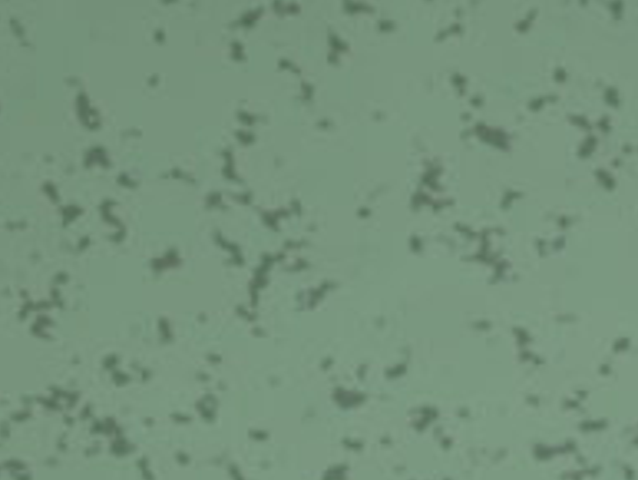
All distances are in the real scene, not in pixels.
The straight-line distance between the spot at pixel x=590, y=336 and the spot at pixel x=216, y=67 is 59 mm.
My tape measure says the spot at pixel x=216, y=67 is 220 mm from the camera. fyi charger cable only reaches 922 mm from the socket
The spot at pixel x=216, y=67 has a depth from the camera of 220 mm.
